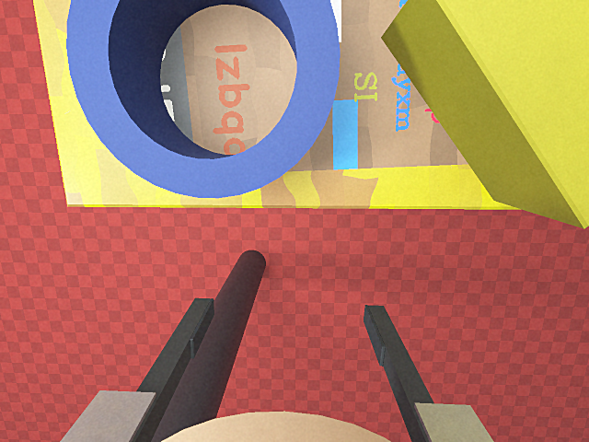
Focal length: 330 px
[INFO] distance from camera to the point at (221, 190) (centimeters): 14.2
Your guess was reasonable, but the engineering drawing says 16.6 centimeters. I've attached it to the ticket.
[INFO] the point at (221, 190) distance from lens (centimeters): 16.6
